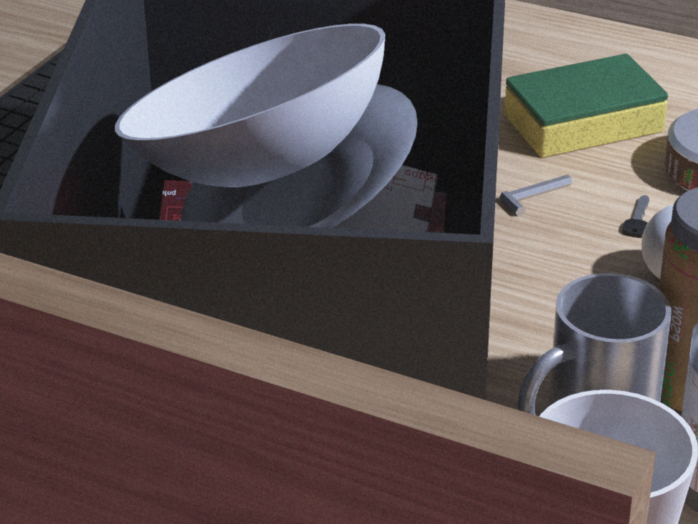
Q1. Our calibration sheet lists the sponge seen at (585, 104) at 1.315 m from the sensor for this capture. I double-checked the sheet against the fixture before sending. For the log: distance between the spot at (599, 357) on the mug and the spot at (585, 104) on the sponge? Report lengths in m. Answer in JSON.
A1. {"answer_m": 0.35}

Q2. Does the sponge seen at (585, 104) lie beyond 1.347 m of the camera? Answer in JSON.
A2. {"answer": false}

